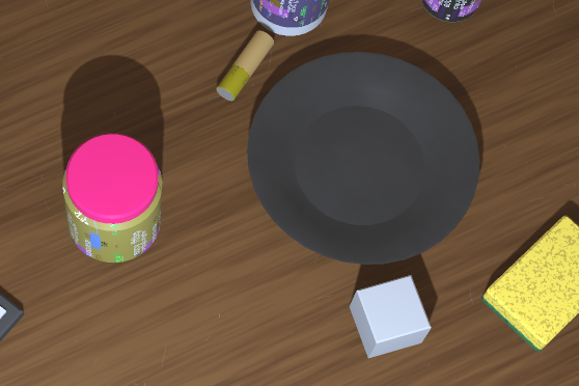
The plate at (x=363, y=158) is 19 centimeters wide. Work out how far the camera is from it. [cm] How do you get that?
True span = 19.0 cm (given)
Edges: (248, 158), (478, 158)
Span in the image = 478 - 248 = 230 px
Focal length: about 1470 px
Depth = focal length * true span / span in the image = 1470 * 19.0 / 230 = 121.4 cm
